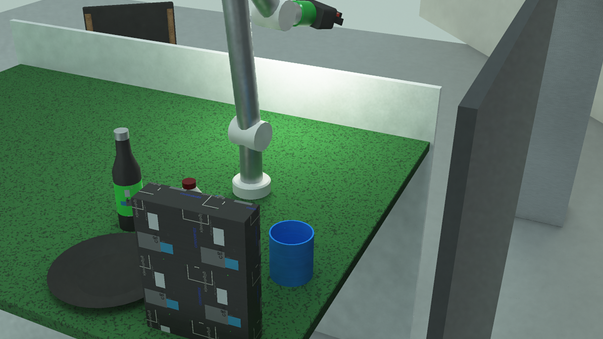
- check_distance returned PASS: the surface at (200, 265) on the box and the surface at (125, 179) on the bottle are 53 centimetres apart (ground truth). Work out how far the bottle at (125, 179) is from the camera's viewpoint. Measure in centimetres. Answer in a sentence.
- The z-distance from the camera to the bottle at (125, 179) is 179cm.
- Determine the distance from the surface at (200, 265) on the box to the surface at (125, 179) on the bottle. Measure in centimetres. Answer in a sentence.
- The vector from the surface at (200, 265) on the box to the surface at (125, 179) on the bottle has a length of 53cm.
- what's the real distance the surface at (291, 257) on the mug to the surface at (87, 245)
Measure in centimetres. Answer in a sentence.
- The straight-line distance between the surface at (291, 257) on the mug and the surface at (87, 245) is 57.8cm.
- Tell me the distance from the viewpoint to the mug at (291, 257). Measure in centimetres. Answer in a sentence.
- Along the camera's viewing axis, the mug at (291, 257) is 161.5cm out.
